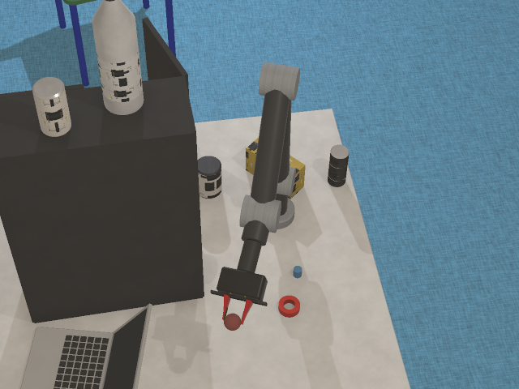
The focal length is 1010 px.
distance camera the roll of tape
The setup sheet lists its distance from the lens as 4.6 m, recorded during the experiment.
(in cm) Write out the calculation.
Depth ≈ 460.0 cm (as stated)
Answer: 460.0 cm
